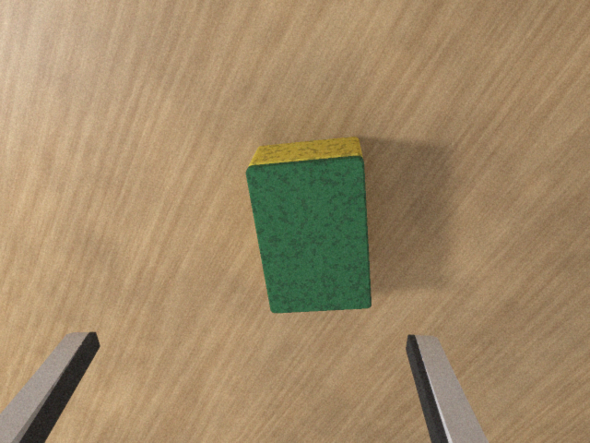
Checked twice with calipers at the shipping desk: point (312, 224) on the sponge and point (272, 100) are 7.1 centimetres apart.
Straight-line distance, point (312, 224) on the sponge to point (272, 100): 7.1 centimetres.
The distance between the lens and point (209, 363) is 31.9 centimetres.
